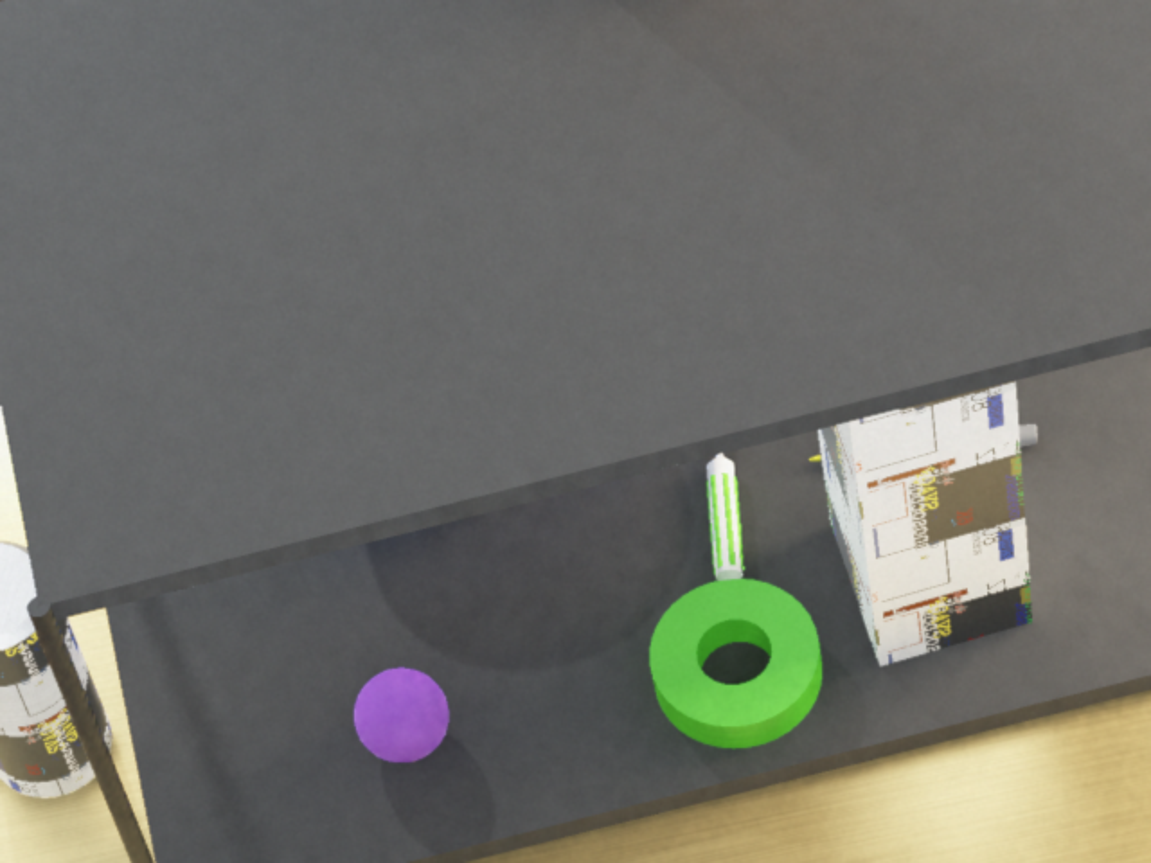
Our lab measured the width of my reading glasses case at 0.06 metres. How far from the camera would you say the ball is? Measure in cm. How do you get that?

Physical size ≈ 3.8 cm
Endpoints: (355, 715), (446, 715)
Size in pixels = 446 - 355 = 91 px
Focal length ≈ 4920 px
Distance from the camera = focal length × physical size / size in pixels = 4920 × 3.8 / 91 = 205.5 cm
